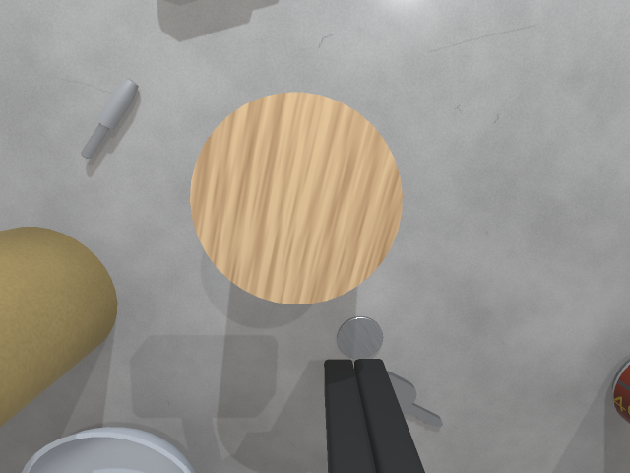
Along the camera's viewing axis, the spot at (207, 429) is 17 cm out.
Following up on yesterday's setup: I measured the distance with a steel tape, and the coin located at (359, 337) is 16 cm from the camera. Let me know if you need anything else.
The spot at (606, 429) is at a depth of 17.9 cm.
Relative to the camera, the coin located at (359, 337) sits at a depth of 16 cm.
